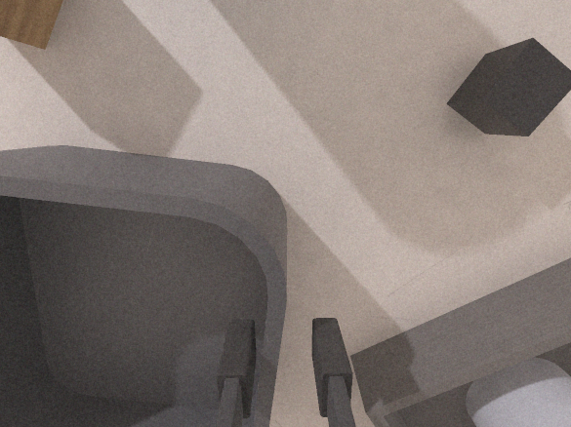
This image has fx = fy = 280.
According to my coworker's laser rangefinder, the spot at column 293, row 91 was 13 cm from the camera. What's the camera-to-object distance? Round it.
13 cm
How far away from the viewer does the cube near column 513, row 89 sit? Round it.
11 cm
